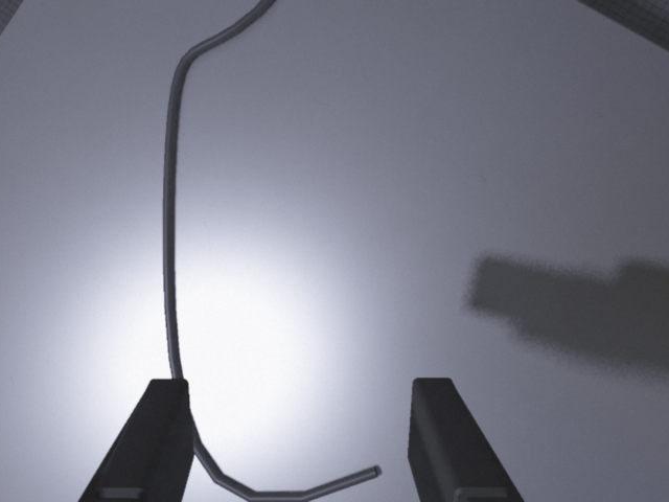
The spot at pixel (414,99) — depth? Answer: The depth of the spot at pixel (414,99) is 28.6cm.
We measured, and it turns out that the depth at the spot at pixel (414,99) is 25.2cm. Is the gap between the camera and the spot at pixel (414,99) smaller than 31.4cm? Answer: yes
